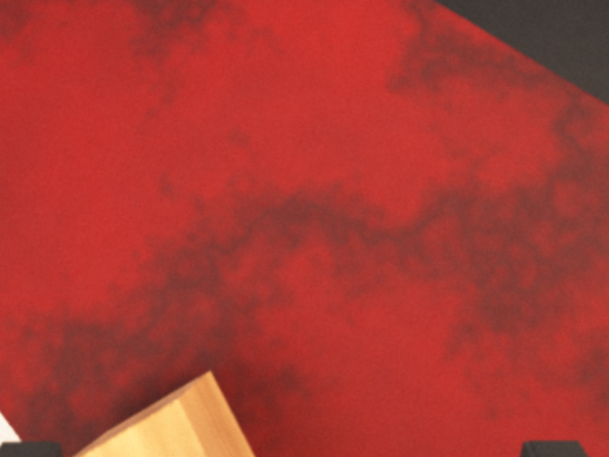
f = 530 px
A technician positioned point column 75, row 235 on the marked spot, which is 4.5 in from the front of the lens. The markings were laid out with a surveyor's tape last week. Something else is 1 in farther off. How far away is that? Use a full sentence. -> Going by the figure you gave, it's 5.5 in.
